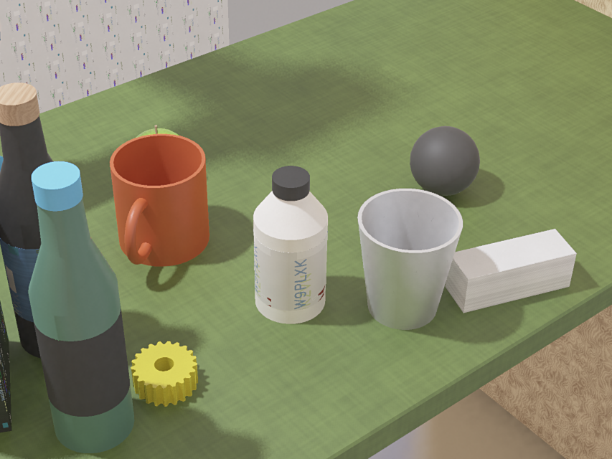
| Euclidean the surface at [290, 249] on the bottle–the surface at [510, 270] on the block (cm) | 19.2 |
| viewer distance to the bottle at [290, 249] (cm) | 87.2 |
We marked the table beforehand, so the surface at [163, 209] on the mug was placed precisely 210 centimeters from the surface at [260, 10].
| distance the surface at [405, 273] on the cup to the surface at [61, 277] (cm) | 27.9 |
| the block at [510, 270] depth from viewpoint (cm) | 91.4 |
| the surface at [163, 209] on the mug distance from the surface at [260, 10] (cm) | 210 |
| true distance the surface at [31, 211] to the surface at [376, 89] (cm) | 52 |
